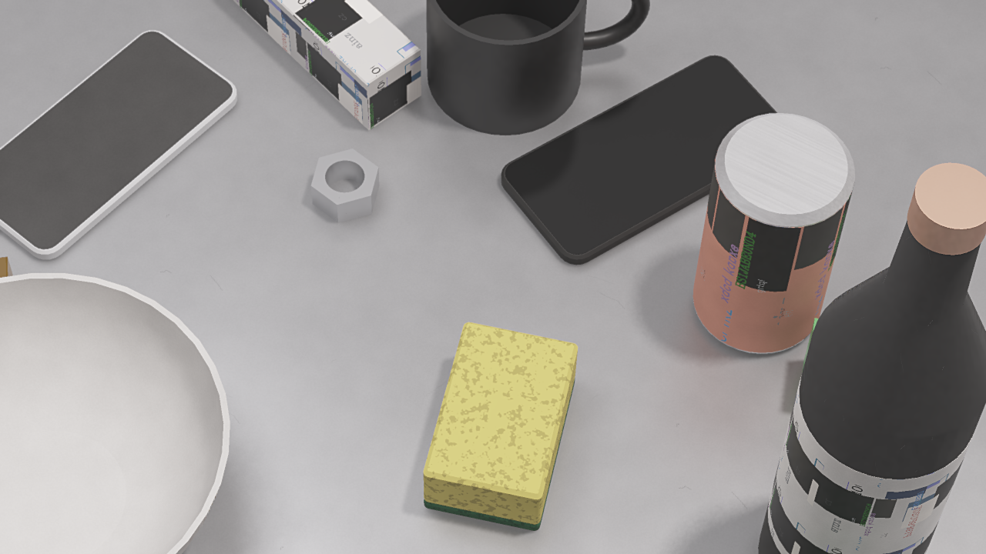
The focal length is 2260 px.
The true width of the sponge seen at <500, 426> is 5.9 cm.
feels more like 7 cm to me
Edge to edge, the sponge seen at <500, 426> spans 5.9 cm.
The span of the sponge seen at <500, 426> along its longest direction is 9.4 cm.
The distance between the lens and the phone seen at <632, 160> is 120.2 cm.
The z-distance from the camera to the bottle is 89.9 cm.
